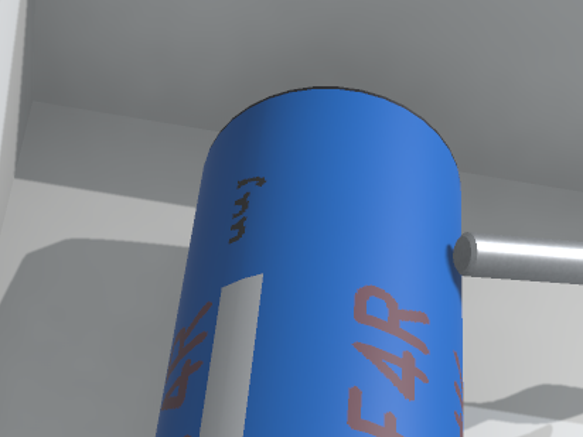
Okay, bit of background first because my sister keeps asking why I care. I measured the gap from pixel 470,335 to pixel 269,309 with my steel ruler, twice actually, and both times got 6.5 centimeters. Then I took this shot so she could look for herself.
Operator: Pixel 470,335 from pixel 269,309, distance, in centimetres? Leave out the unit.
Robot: 6.5
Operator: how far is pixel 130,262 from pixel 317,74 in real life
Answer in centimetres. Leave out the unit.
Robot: 4.2
